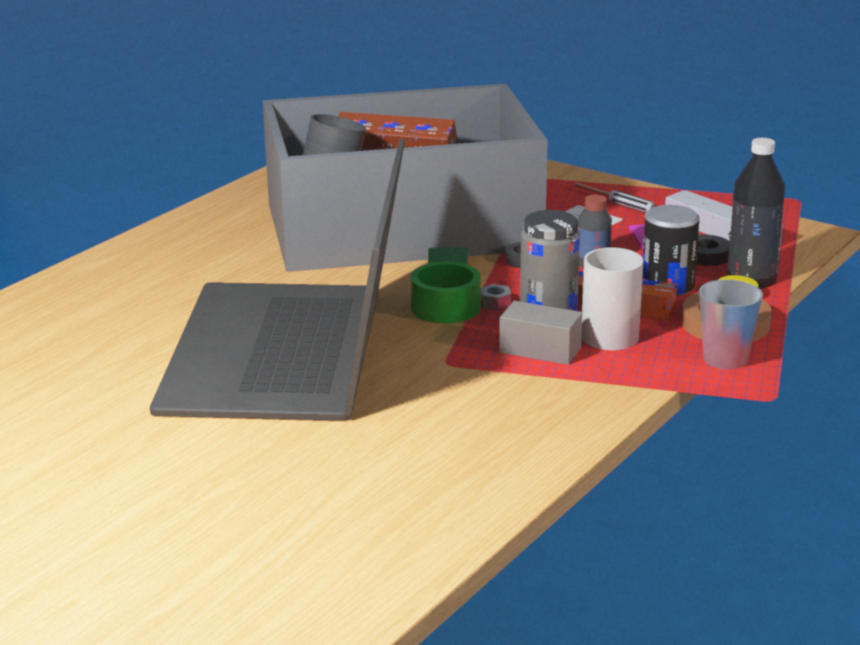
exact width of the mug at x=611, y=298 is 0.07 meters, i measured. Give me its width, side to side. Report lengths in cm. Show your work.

True span ≈ 7.0 cm (as stated)
There's nothing to calculate: the width is 7.0 cm.
